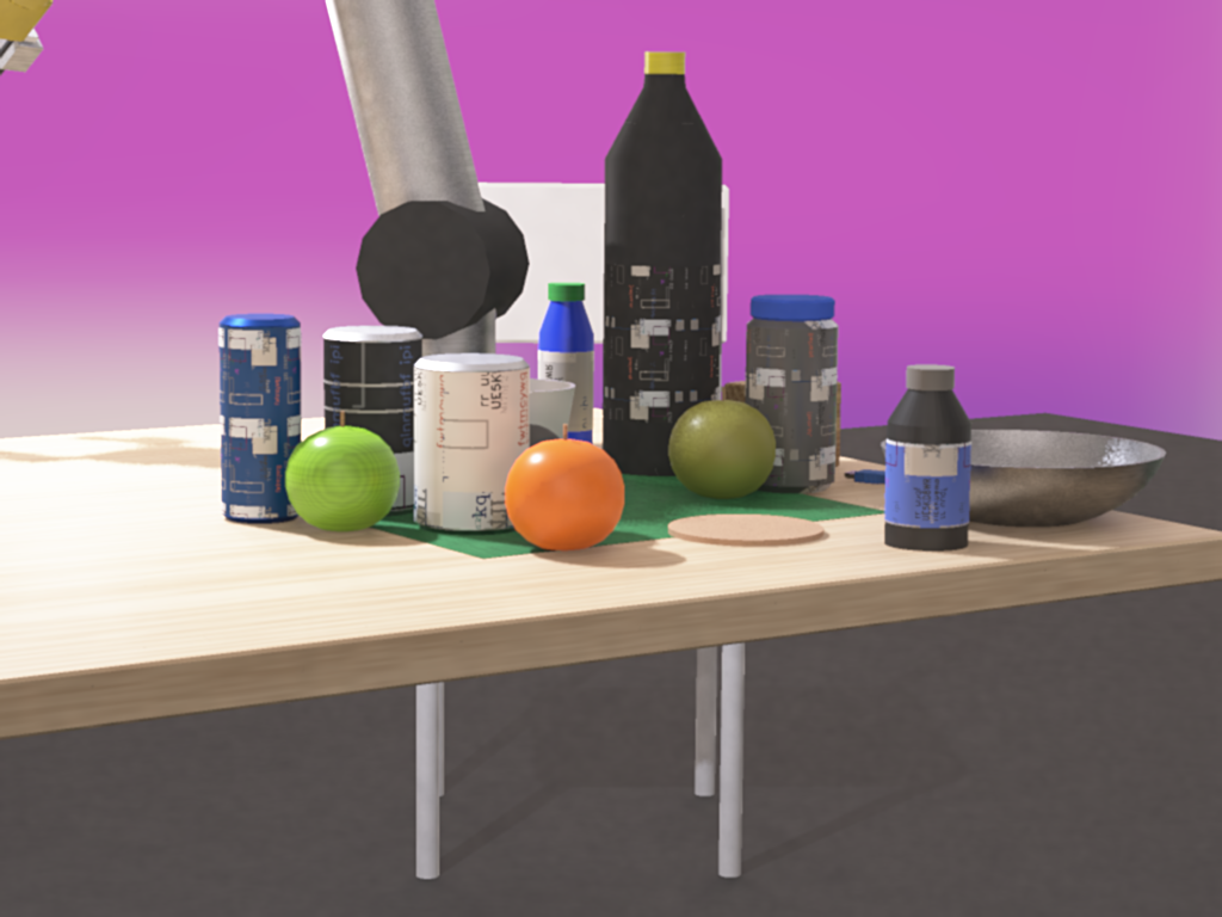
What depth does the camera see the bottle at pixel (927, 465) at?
Roughly 161 centimeters.
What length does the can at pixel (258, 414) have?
Roughly 14 centimeters.
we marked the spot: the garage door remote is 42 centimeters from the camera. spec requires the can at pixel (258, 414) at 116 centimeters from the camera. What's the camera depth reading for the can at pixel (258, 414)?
Roughly 168 centimeters.
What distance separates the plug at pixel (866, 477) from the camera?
Roughly 190 centimeters.
